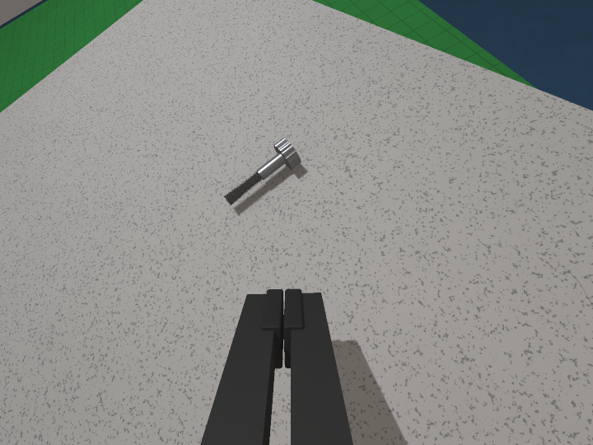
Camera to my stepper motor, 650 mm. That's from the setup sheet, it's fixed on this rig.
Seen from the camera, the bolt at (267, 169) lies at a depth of 169 mm.
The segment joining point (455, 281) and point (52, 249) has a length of 281 mm.
